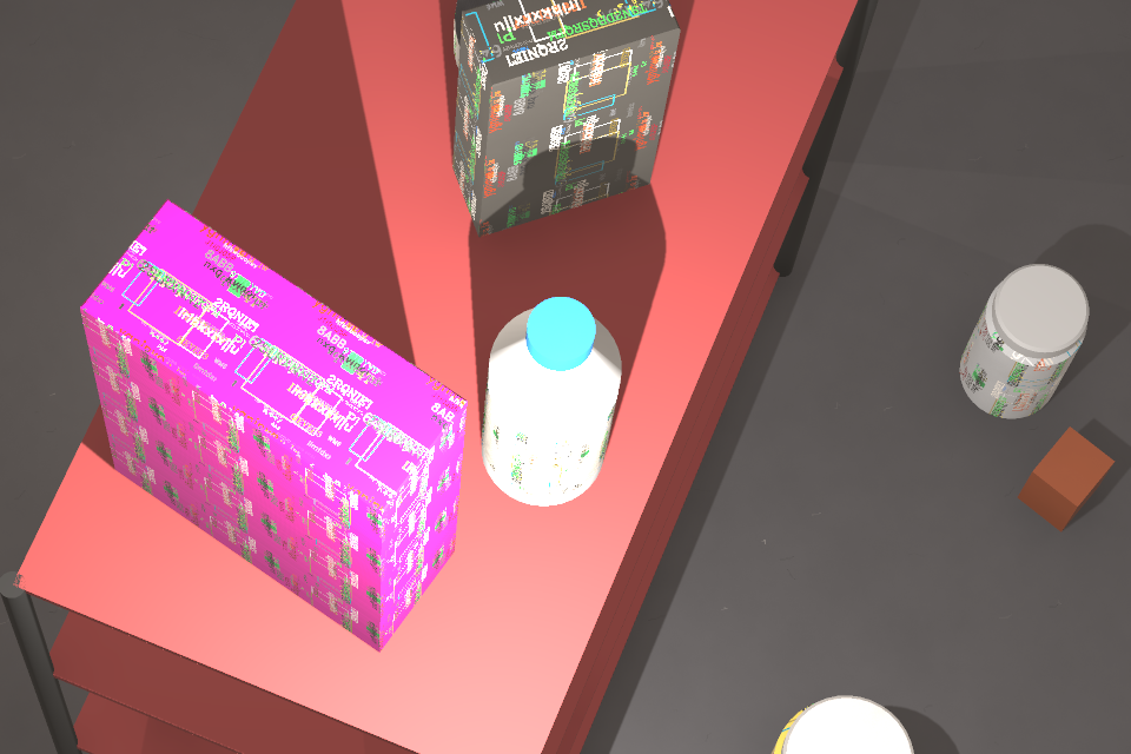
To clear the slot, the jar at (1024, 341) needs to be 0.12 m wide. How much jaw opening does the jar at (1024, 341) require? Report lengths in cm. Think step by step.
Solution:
Distance ≈ 208.6 cm
Opposite edges: (979, 318), (1069, 363)
Size in pixels = √((1069 - 979)² + (363 - 318)²) = 101 px
Focal length ≈ 3450 px
Real size = distance · size in pixels / focal length = 208.6 · 101 / 3450 = 6.1 cm
